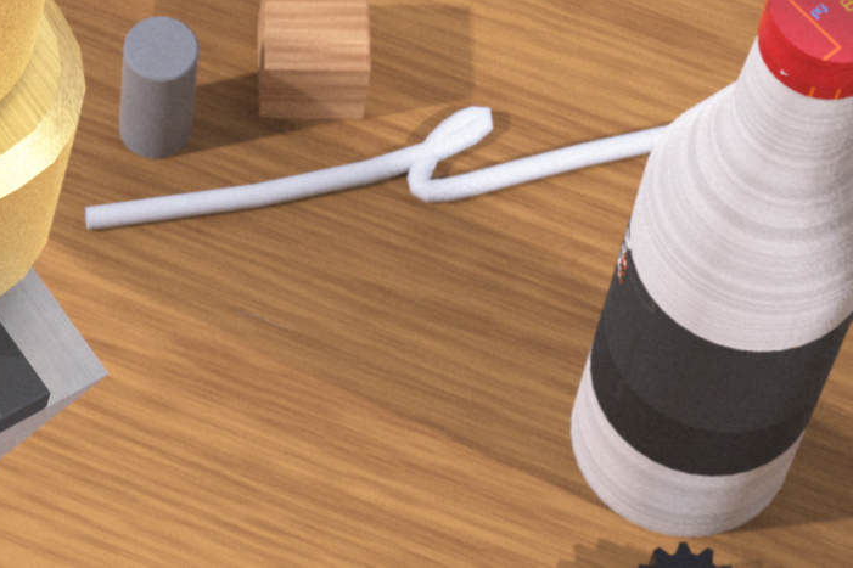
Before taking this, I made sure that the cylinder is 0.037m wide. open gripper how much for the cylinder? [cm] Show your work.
Actual size ≈ 3.7 cm (your figure)
No estimate is needed, so the answer is 3.7 cm.
